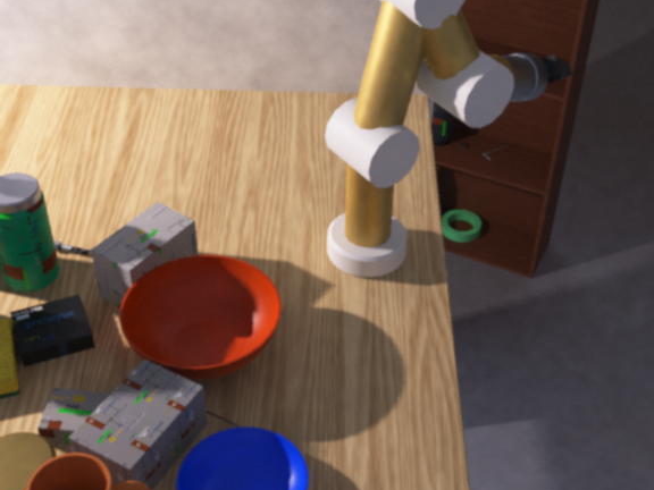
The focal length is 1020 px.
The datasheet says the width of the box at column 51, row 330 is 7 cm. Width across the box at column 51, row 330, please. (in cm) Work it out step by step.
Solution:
Physical size ≈ 7.0 cm (your figure)
Answer: 7.0 cm
